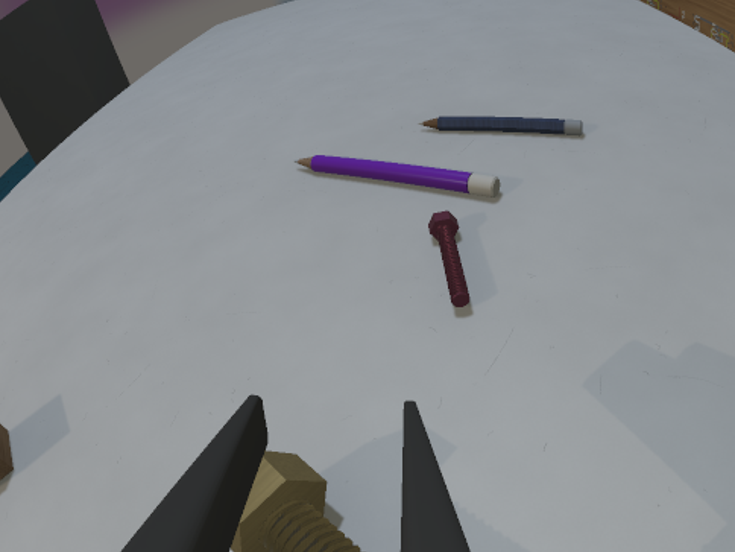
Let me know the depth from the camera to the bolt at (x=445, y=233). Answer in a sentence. The camera is 22.3 cm from the bolt at (x=445, y=233).
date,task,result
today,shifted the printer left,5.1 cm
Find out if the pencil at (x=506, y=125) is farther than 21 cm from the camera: yep
